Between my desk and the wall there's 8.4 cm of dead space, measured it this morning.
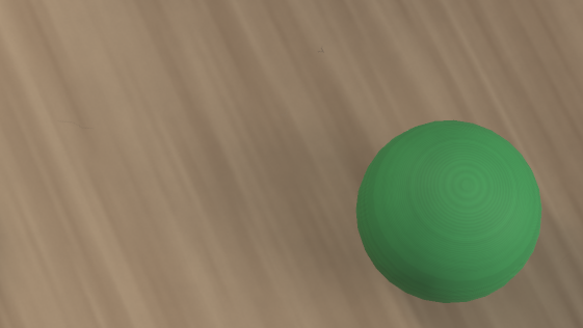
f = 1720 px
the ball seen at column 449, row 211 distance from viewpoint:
50 cm
